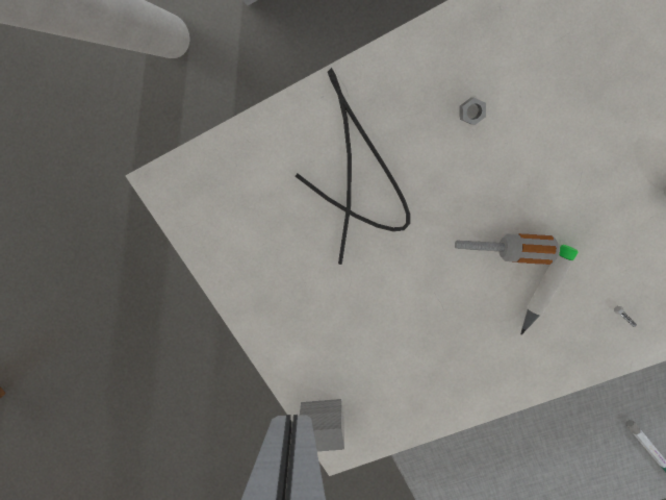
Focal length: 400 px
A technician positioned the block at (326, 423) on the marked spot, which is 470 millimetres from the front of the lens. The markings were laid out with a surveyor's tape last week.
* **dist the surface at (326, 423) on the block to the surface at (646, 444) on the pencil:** 421 millimetres
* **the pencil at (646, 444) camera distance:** 515 millimetres
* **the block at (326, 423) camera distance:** 470 millimetres
